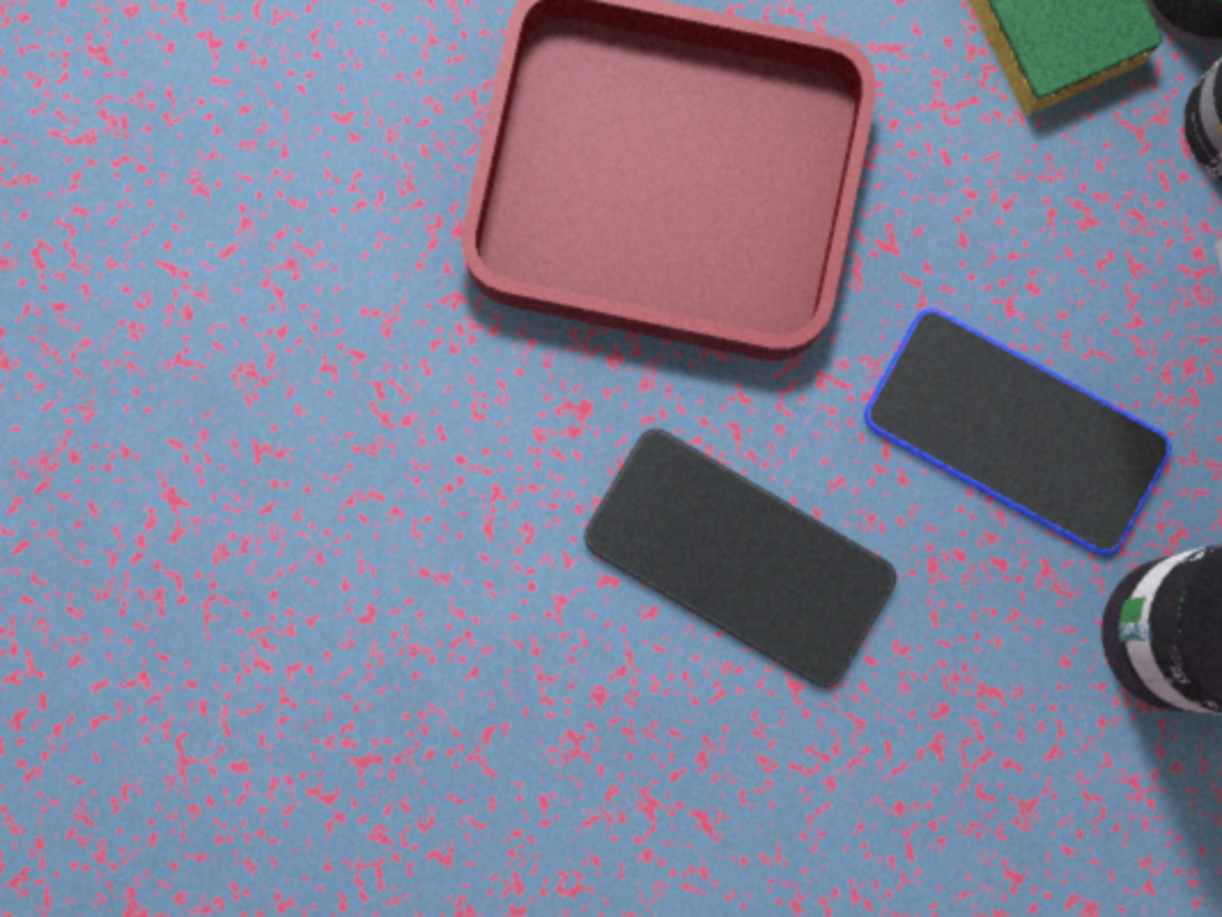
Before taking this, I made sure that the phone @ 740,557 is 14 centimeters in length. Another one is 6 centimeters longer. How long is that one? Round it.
20 centimeters
